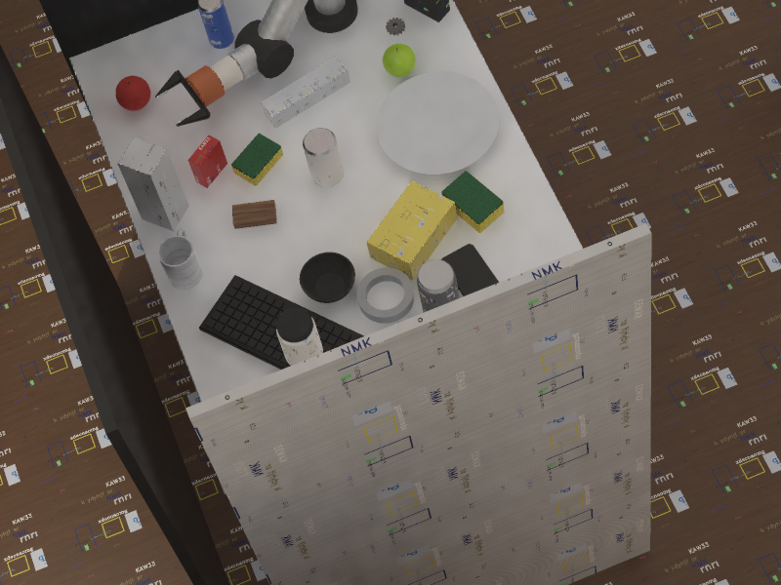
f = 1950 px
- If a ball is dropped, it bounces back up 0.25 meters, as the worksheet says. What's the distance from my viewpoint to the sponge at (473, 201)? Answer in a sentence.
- The sponge at (473, 201) is at a depth of 3.76 meters.
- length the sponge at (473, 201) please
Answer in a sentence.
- The span of the sponge at (473, 201) along its longest direction is 0.11 meters.
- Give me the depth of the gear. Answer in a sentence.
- The gear sits 4.02 meters from the camera.
